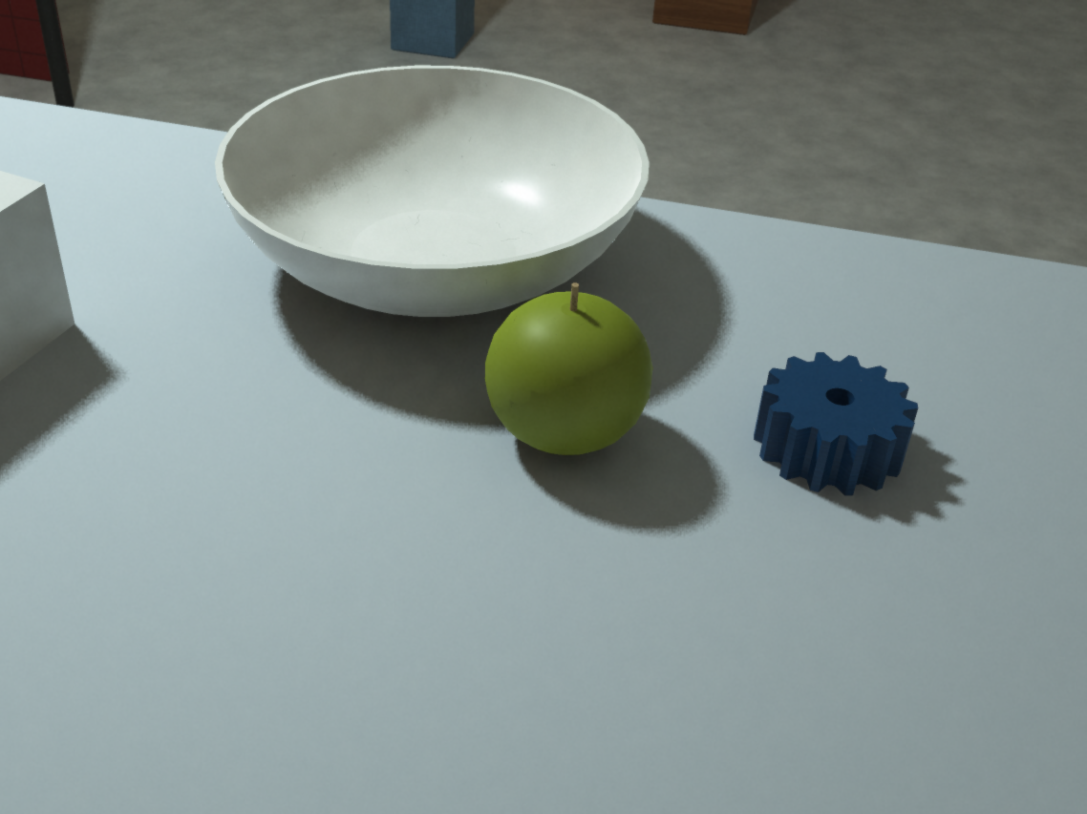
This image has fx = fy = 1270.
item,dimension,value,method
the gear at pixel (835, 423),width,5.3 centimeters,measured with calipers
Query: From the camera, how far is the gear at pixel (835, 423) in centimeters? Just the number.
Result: 44.9
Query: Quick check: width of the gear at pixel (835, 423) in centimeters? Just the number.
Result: 5.3
